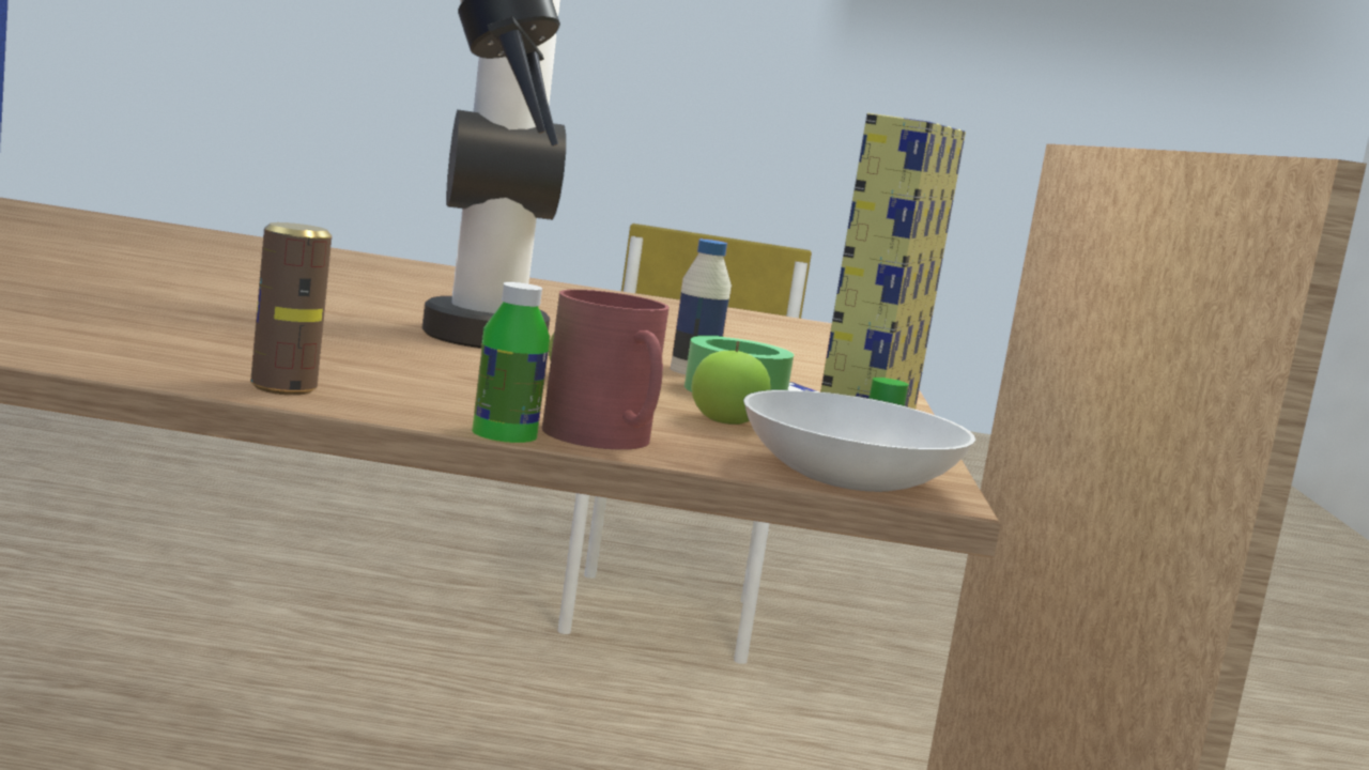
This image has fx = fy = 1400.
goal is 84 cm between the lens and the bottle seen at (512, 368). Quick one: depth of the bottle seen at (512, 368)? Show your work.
Physical size ≈ 12.2 cm
Edges: (503, 440), (523, 283)
Apparent size = √((523 − 503)² + (440 − 283)²) = 158 px
Depth = focal length × physical size ÷ apparent size = 1400 × 12.2 ÷ 158 = 108.1 cm
